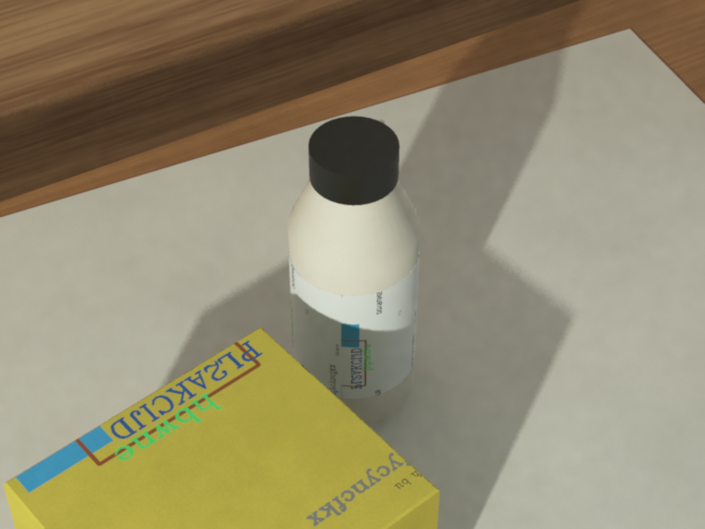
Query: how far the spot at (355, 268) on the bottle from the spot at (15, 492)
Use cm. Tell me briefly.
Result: 13.3 centimetres
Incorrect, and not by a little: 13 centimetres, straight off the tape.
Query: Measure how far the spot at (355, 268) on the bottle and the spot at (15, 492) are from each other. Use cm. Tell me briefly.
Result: Straight line: 13 centimetres.
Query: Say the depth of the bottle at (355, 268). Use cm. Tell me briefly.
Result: 49.4 centimetres.
